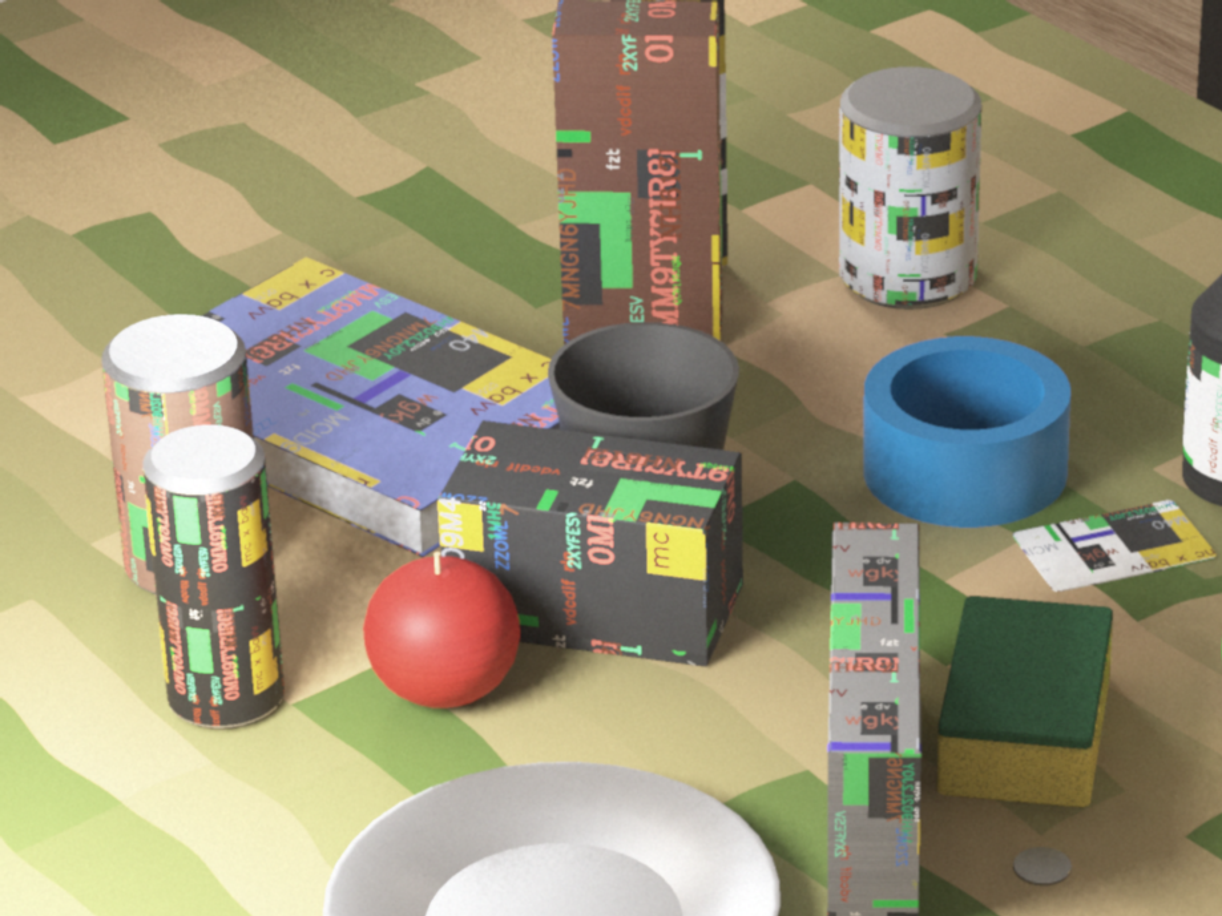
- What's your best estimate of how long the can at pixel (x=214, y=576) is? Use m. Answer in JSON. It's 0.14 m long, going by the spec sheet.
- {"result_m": 0.14}
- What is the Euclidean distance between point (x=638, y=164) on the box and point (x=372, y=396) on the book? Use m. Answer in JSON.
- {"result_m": 0.18}
